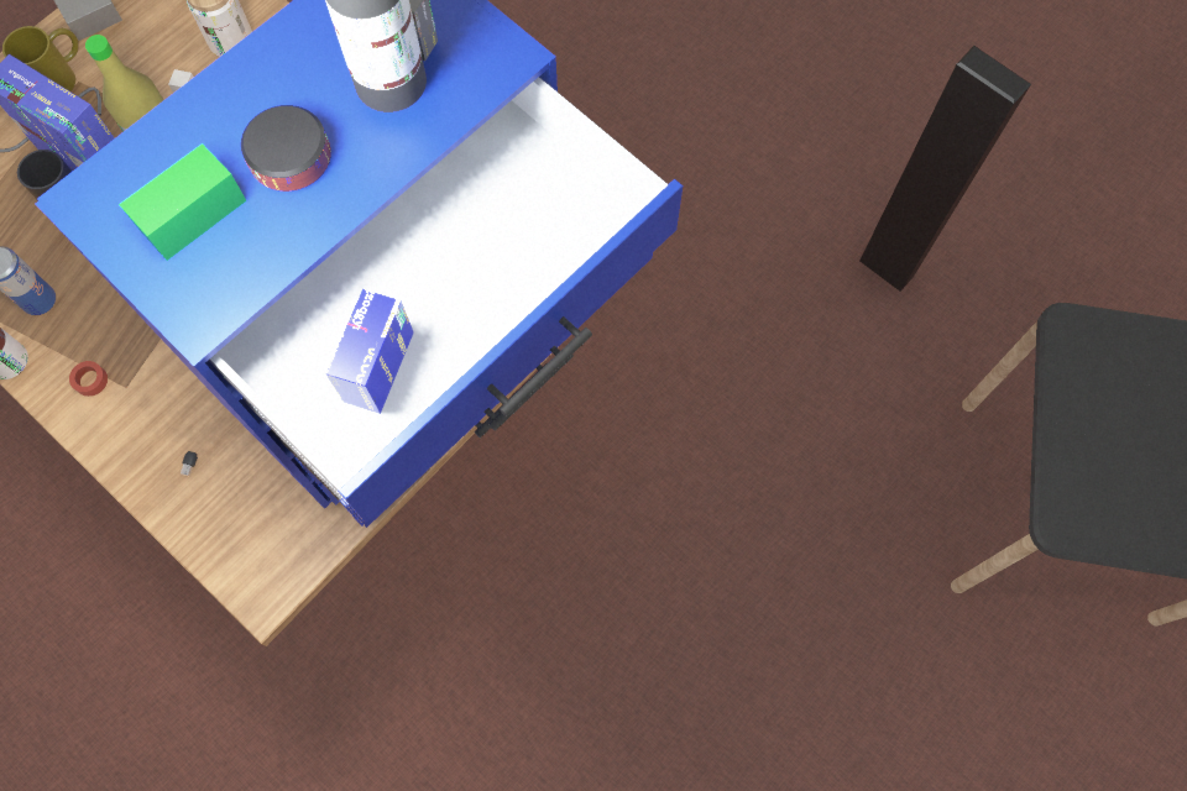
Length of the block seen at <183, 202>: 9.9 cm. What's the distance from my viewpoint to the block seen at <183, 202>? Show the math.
Real size: about 9.9 cm (as stated)
Opposite edges: (142, 233), (227, 169)
Size in pixels = sqrt((227 - 142)^2 + (233 - 169)^2) = 106 px
Focal length: about 1130 px
Depth = focal length * real size / size in pixels = 1130 * 9.9 / 106 = 105.5 cm
